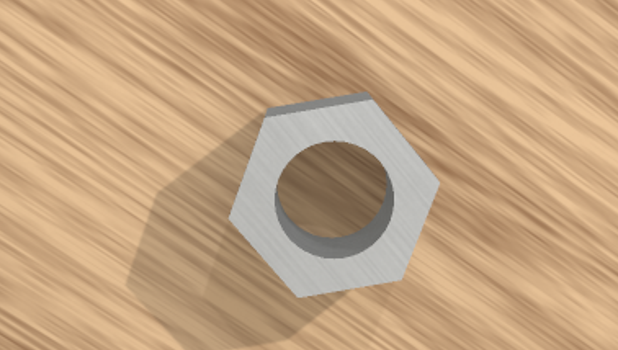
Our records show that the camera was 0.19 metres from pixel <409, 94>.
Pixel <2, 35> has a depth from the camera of 0.188 metres.
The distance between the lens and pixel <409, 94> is 0.19 metres.
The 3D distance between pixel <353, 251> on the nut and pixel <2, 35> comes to 0.072 metres.
